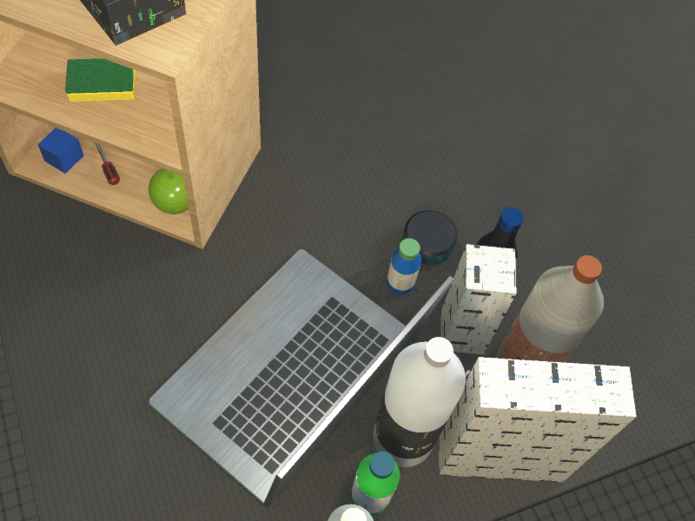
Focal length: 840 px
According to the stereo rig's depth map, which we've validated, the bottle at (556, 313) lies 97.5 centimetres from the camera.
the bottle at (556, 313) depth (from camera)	97.5 centimetres
